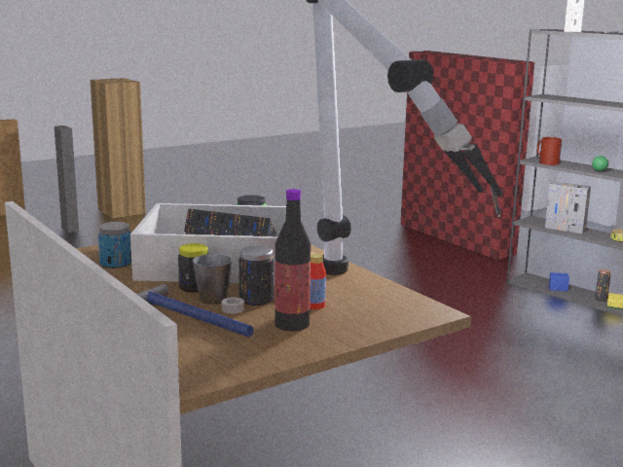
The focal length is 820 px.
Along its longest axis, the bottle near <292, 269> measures 0.31m.
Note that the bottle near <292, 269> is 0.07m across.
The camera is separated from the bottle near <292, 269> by 1.68m.
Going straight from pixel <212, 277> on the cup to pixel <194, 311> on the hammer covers 0.1m.
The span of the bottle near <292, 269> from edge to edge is 0.07m.
